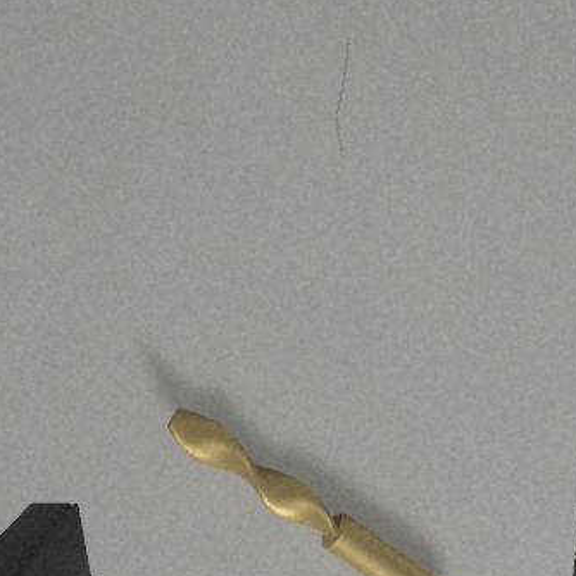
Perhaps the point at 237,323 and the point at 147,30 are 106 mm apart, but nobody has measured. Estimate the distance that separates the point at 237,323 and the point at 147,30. 85 mm
